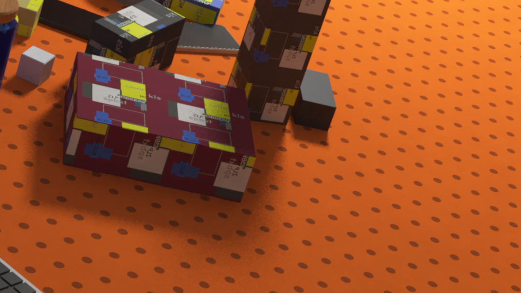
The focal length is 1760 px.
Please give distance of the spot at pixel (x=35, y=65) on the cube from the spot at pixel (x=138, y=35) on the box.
My estimate is 0.4ft.

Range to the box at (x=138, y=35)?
7ft from the camera.

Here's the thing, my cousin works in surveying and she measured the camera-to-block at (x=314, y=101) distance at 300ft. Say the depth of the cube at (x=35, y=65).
6.8ft, roughly.

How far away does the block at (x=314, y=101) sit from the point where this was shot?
Roughly 7.2ft. The 300ft figure must have the wrong number or unit.

